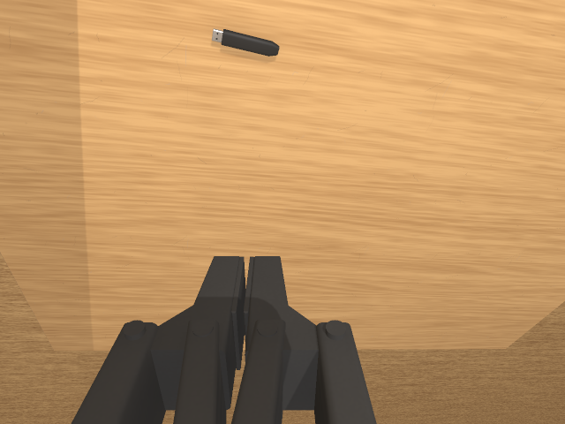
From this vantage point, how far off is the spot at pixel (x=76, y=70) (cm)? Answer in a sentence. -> It's about 28.1 centimetres away.
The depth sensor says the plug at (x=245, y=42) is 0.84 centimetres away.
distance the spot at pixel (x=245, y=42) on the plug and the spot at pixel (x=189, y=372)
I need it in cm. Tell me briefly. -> roughly 25 centimetres
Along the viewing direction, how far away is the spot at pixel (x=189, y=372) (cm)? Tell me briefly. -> Approximately 7.3 centimetres.
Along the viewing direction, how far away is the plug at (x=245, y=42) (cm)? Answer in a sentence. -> That 0.84 centimetres doesn't fit this picture. I'd estimate 27.1 centimetres.
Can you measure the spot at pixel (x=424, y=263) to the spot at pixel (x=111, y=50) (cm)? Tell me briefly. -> approx 42 centimetres
